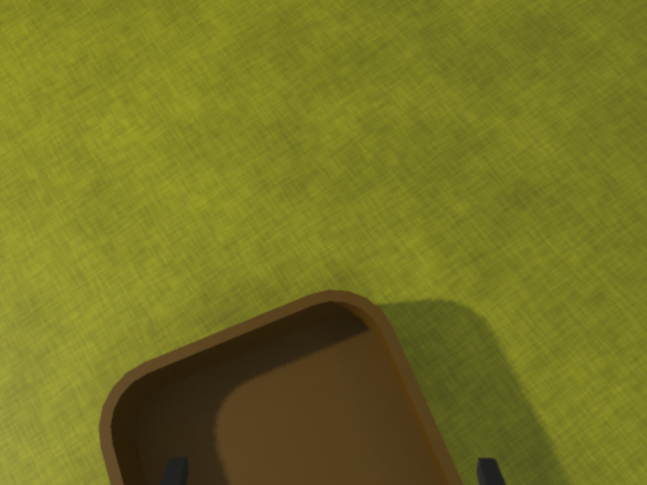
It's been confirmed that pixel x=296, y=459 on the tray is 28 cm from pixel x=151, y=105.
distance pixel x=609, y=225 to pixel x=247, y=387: 25.7 cm
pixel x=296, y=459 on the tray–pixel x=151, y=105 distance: 28 cm
